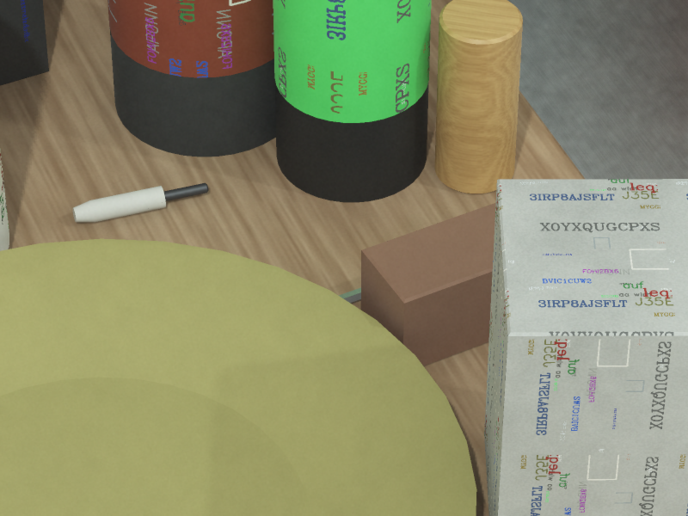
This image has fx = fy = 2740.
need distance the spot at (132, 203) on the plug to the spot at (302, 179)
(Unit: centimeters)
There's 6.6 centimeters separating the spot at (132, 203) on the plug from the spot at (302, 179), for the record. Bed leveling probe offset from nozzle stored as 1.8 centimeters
6.6 centimeters
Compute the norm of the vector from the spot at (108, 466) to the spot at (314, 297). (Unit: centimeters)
I get 9.9 centimeters.
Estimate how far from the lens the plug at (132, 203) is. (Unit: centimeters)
104.1 centimeters.
